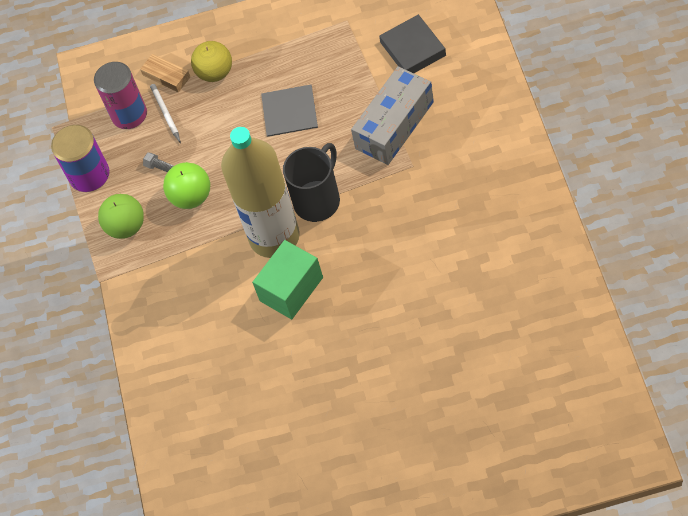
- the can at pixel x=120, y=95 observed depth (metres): 2.48
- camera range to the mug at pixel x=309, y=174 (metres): 2.45
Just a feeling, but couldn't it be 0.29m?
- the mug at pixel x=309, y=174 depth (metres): 2.45
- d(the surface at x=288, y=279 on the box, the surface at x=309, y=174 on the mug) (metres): 0.23
